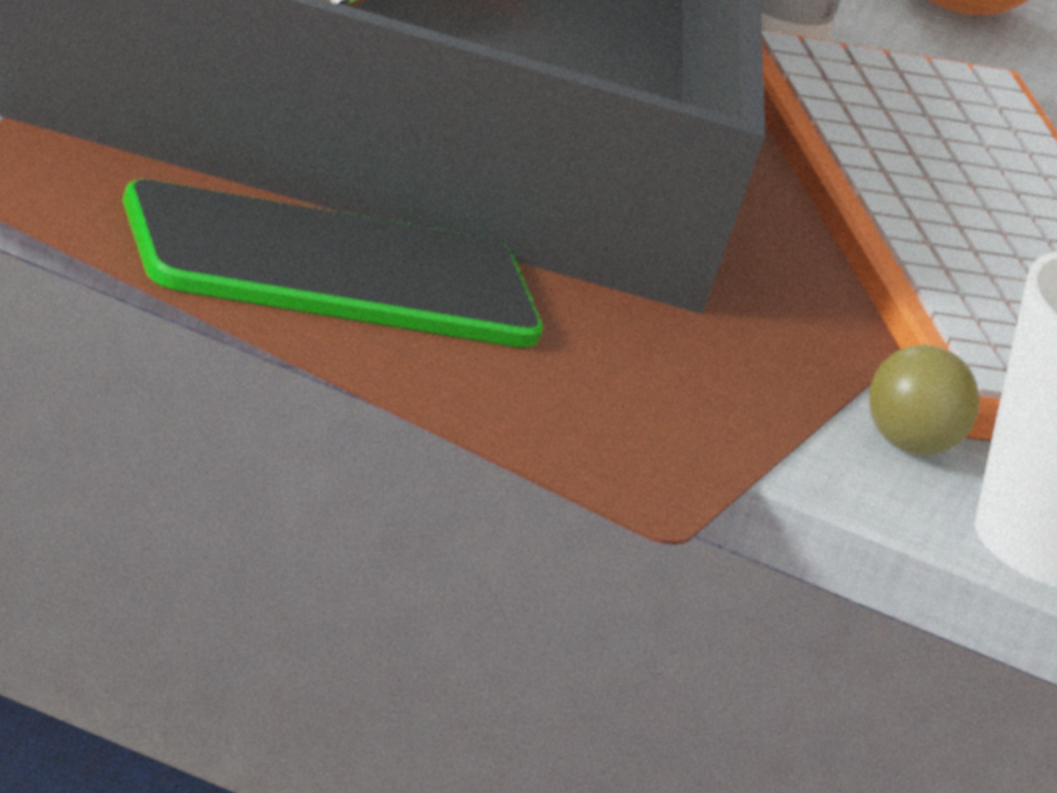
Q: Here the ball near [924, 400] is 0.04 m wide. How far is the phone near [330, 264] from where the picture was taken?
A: about 2.32 m
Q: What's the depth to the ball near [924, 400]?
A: about 2.34 m
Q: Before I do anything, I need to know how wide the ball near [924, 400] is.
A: 0.04 m
